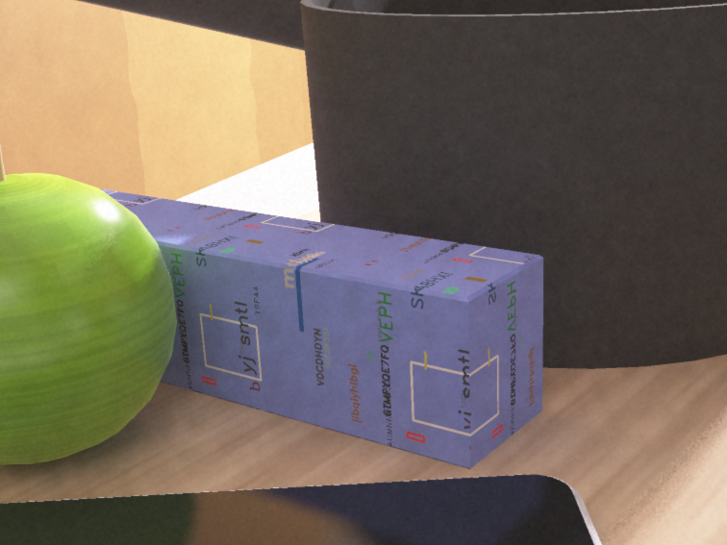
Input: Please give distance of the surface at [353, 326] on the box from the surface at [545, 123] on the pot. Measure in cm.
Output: 7.4 cm
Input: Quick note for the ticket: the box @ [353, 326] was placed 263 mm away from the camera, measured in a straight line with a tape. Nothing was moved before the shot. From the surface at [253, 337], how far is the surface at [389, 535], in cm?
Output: 8.4 cm
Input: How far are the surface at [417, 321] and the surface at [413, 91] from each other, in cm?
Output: 7.6 cm
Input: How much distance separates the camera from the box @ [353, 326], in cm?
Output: 26.3 cm
